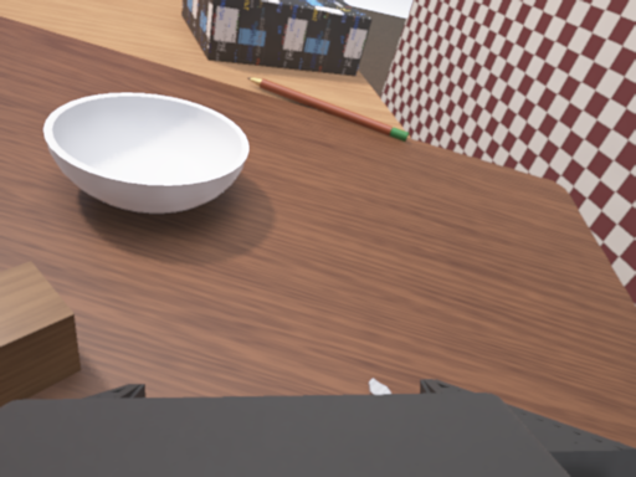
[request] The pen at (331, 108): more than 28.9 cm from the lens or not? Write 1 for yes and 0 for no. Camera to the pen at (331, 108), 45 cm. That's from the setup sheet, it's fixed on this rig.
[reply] 1
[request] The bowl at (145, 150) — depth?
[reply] 30.7 cm
